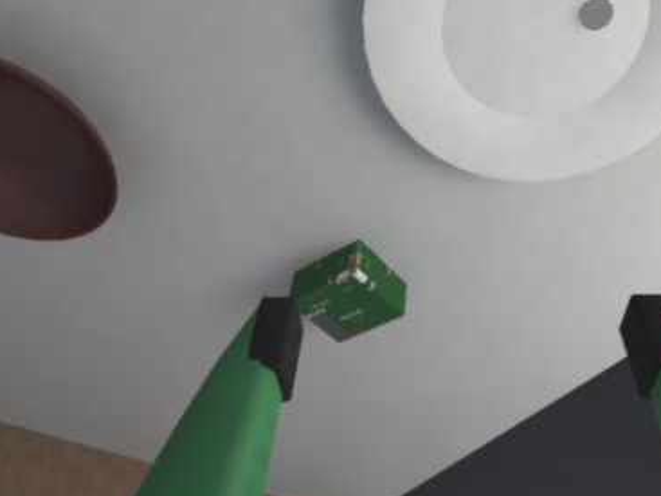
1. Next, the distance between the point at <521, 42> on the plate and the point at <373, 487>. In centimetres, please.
Approximately 68.2 centimeters.
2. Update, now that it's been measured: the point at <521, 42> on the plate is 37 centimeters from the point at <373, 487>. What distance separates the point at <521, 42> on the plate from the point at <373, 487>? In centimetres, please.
It's 37 centimeters.
